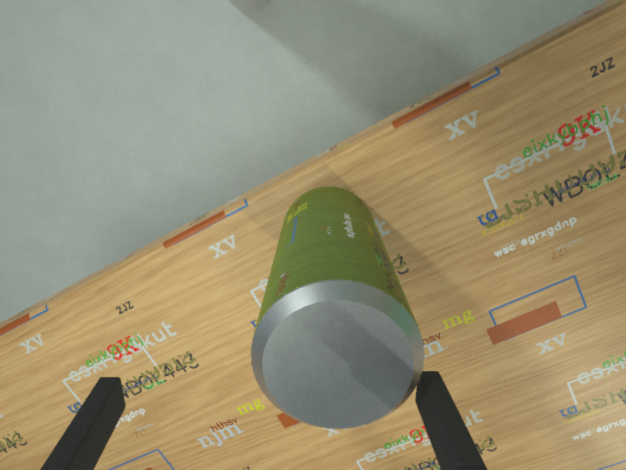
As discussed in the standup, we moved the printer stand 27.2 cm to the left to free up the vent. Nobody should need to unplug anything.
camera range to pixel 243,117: 82.2 cm
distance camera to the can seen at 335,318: 12.3 cm
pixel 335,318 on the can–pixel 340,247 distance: 3.3 cm
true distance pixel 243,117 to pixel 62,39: 36 cm
